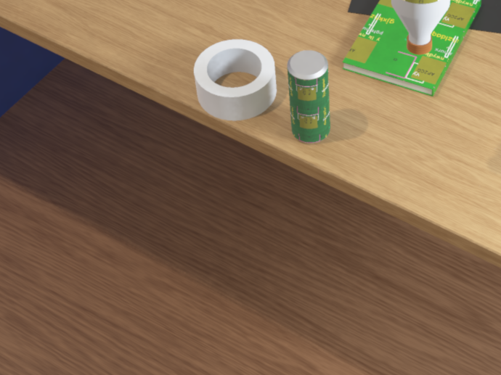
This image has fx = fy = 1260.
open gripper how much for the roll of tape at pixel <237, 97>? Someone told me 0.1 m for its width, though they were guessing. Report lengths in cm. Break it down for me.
Depth ≈ 172.5 cm
Edges: (196, 84), (274, 75)
Size in the image = √((274 − 196)² + (84 − 75)²) = 79 px
Actual size = depth × size in the image / focal length = 172.5 × 79 / 1260 = 10.8 cm
